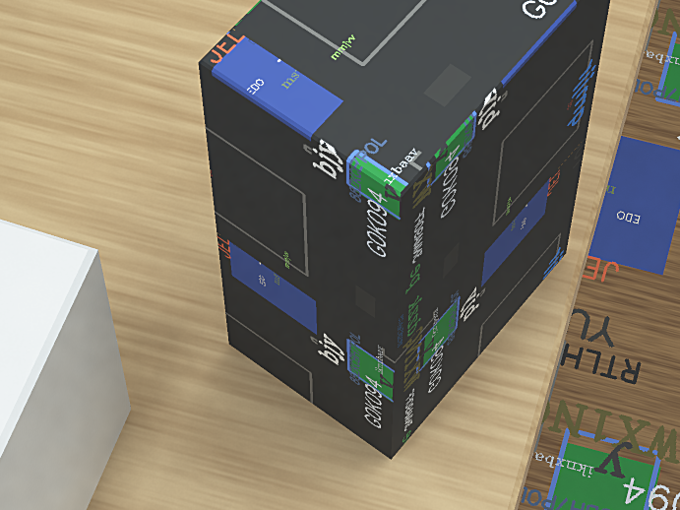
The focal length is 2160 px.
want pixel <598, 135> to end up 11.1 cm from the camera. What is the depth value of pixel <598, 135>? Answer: approximately 75.8 cm
